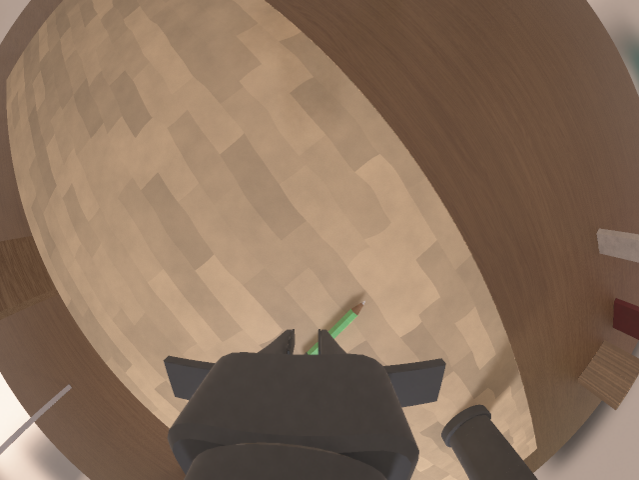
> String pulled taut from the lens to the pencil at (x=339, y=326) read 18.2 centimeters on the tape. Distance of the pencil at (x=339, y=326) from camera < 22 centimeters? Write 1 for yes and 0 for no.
1
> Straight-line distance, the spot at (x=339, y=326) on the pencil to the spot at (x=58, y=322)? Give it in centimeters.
Roughly 135.1 centimeters
